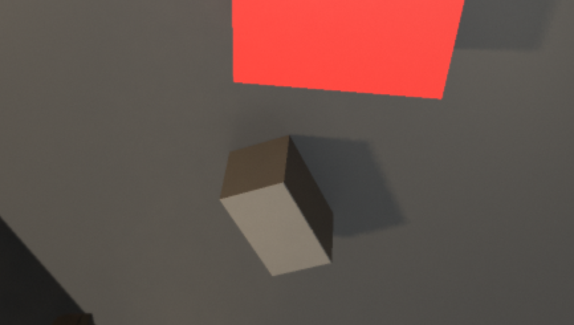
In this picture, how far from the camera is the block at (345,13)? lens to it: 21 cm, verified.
21 cm
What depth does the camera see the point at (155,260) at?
34.4 cm
